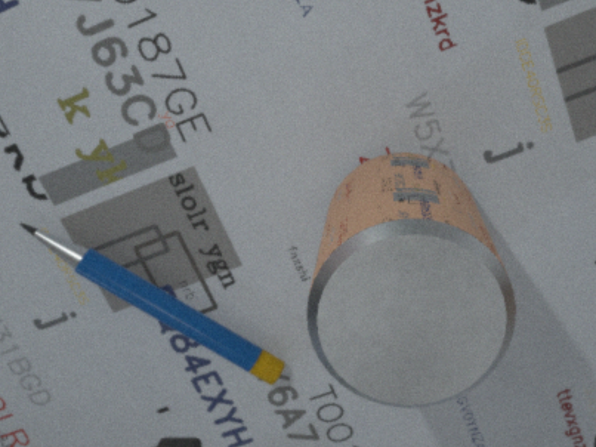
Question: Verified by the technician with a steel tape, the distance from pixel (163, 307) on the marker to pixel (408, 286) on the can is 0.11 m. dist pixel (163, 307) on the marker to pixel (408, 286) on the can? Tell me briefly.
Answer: No need to estimate: it's 0.11 m.

